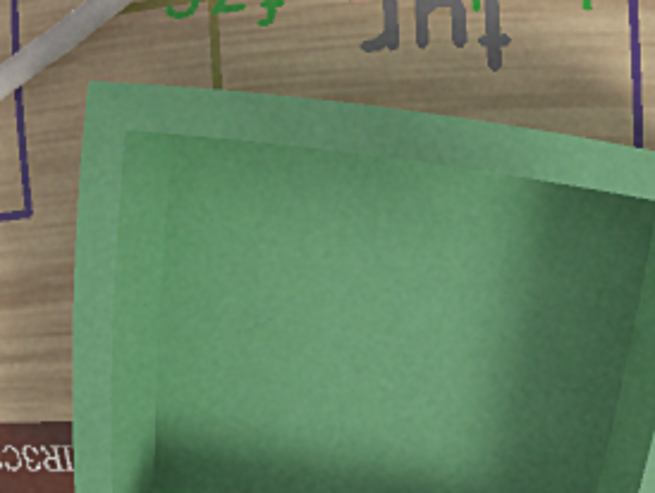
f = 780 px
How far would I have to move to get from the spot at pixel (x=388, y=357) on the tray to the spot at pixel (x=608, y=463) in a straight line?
0.049 m

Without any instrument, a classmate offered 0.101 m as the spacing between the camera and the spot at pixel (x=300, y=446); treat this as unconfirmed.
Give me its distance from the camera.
0.153 m

